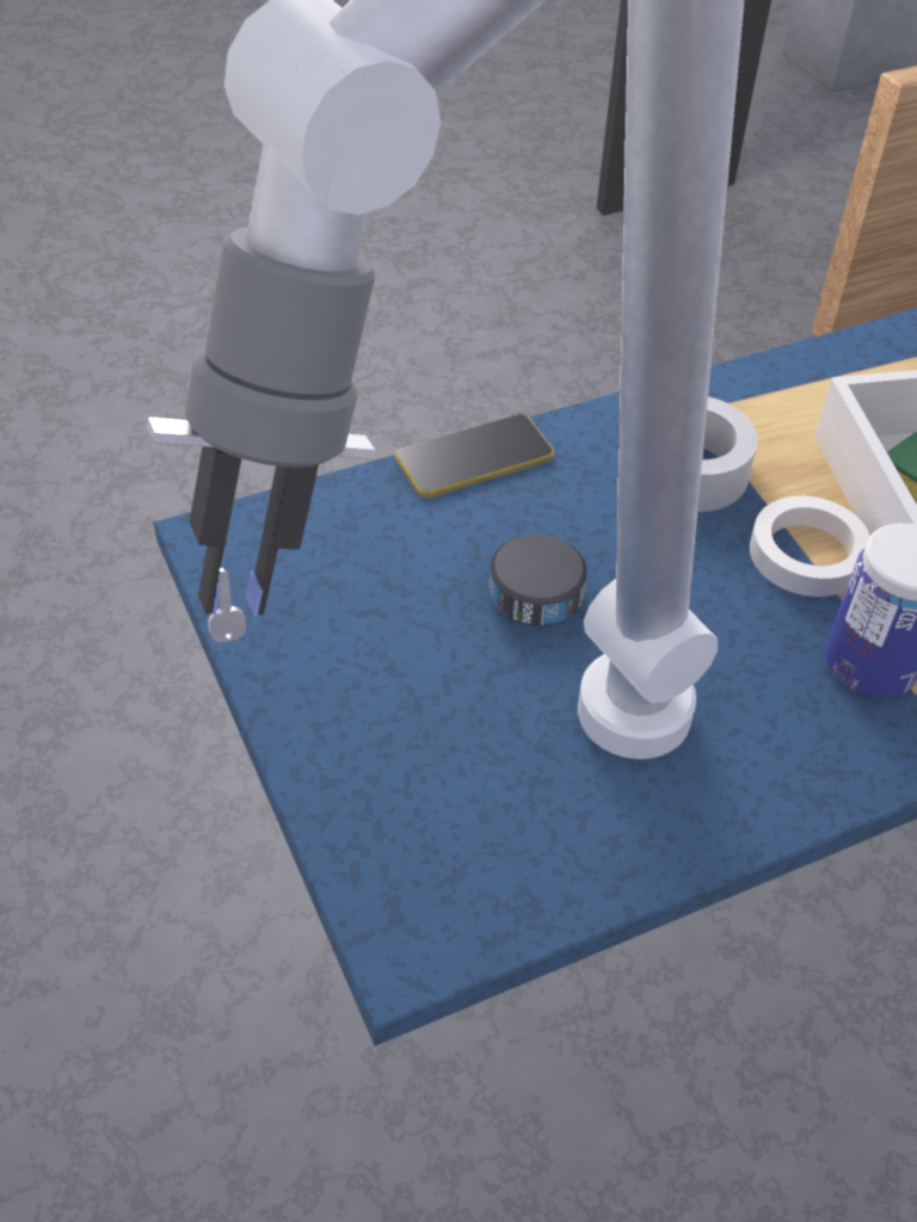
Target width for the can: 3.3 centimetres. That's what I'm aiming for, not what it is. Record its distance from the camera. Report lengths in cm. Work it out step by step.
True span ≈ 8.3 cm
Endpoints: (490, 576), (585, 583)
Span in the image = √((585 − 490)² + (583 − 576)²) = 95 px
Focal length ≈ 1340 px
Depth = focal length × true span / span in the image = 1340 × 8.3 / 95 = 117.1 cm
